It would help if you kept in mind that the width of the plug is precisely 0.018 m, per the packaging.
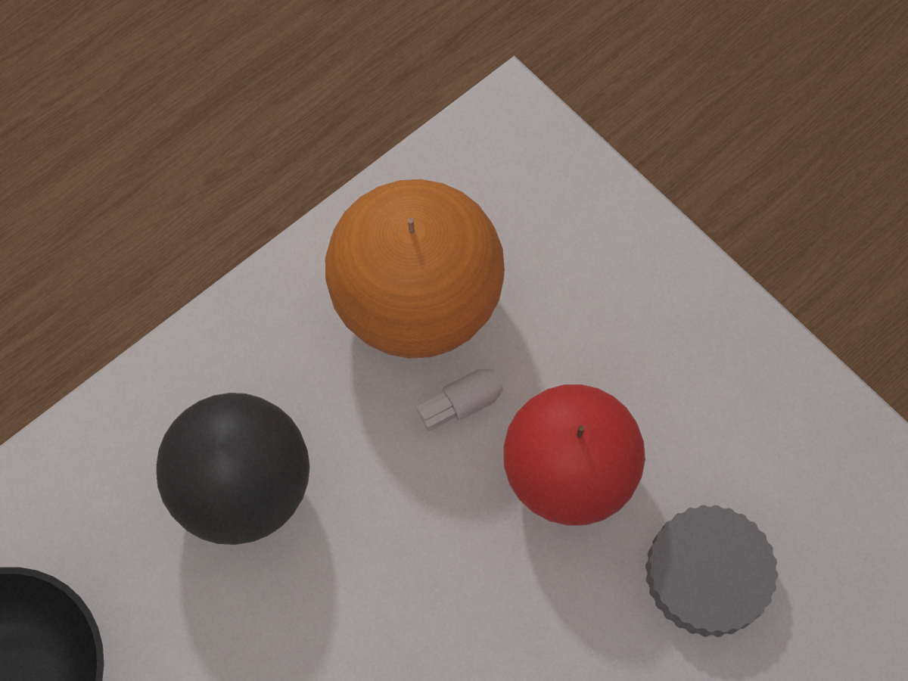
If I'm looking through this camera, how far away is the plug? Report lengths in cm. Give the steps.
Actual span = 1.8 cm (as stated)
Endpoints: (451, 382), (468, 415)
Apparent span = √((468 - 451)² + (415 - 382)²) = 37 px
Focal length ≈ 1230 px
Distance = focal length × actual span / apparent span = 1230 × 1.8 / 37 = 59.8 cm
